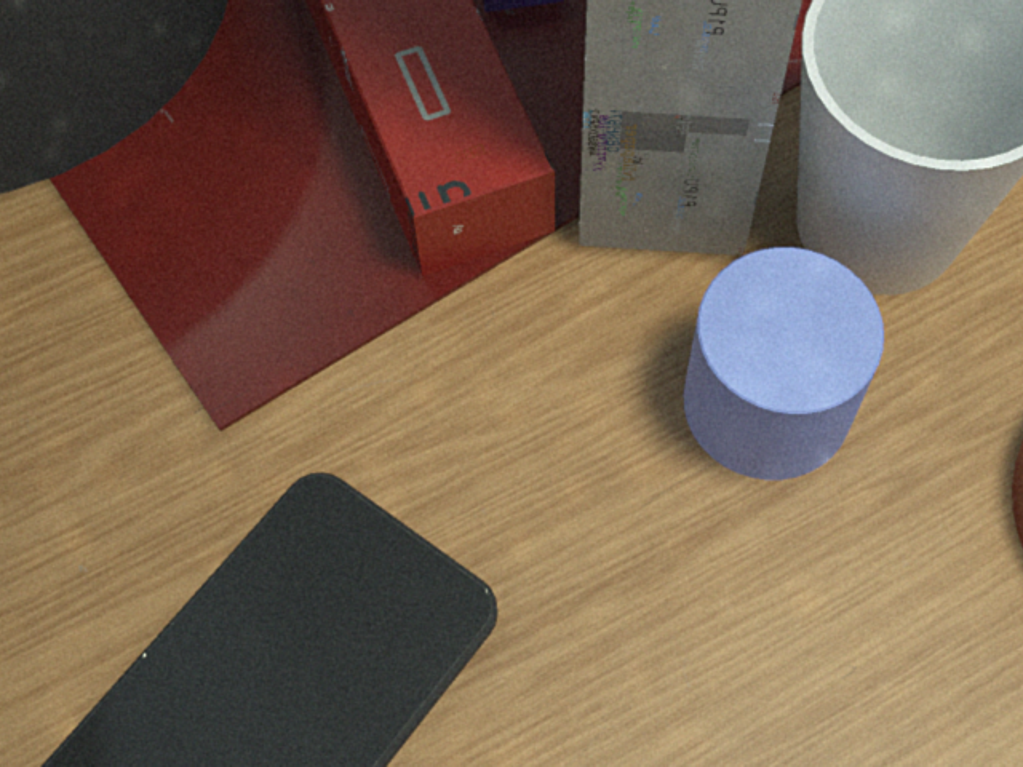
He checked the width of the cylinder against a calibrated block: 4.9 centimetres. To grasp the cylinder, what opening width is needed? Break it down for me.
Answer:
Actual size = 4.9 cm (your figure)
Answer: 4.9 cm
